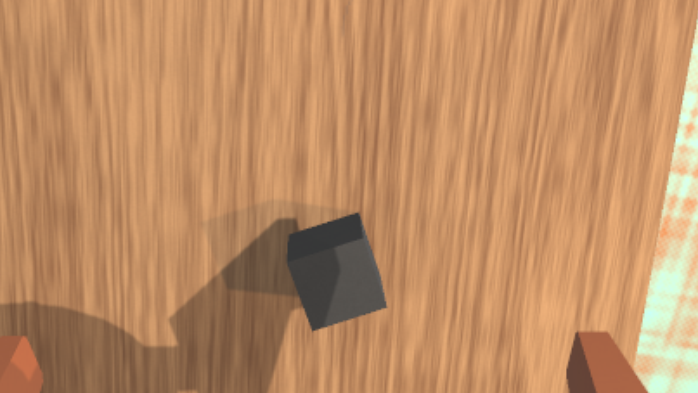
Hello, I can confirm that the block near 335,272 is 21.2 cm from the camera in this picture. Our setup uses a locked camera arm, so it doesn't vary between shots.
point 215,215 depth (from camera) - 22.8 cm
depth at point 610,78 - 22.1 cm
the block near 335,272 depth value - 21.2 cm
